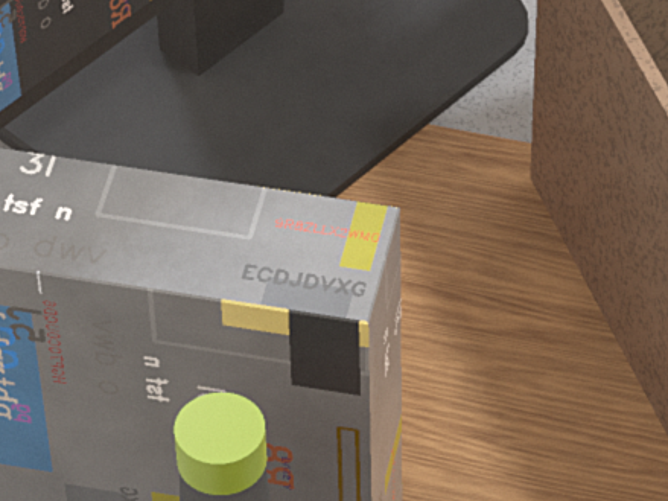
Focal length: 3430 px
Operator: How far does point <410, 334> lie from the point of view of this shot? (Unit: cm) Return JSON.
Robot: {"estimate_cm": 146}
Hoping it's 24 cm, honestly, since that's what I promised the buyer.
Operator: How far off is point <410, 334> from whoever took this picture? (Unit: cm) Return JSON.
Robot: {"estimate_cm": 146}
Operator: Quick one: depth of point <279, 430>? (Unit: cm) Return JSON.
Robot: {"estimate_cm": 126}
